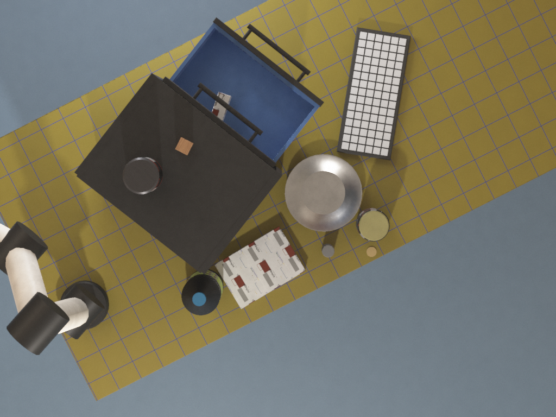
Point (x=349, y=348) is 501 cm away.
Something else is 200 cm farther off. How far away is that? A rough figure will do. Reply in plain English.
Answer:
That comes to 701 cm.
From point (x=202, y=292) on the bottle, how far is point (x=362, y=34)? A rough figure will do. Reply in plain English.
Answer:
A string stretched from point (x=202, y=292) on the bottle to point (x=362, y=34) would measure 80 cm.
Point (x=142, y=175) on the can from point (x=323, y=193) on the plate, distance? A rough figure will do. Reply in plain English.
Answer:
Between point (x=142, y=175) on the can and point (x=323, y=193) on the plate, the distance is 80 cm.
